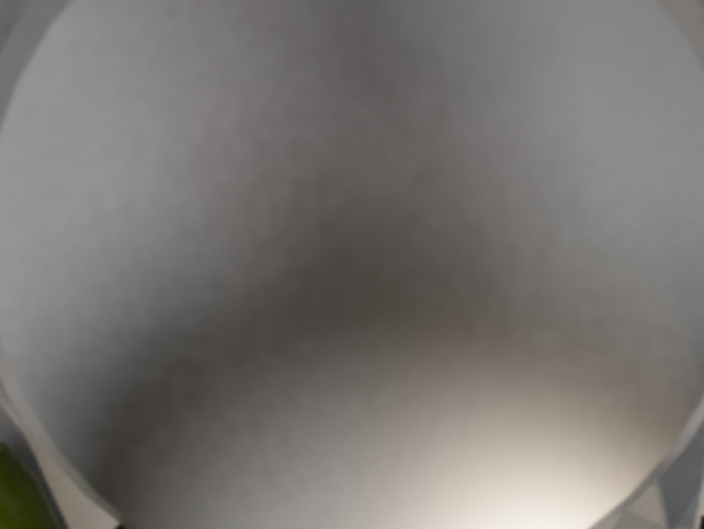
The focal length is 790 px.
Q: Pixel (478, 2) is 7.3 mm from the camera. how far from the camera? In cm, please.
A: It looks closer to 7.3 cm, so I'd double-check that 7.3 mm.
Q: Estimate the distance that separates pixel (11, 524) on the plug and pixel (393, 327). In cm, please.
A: ~7.2 cm
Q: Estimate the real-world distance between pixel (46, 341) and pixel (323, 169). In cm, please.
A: ~3.4 cm
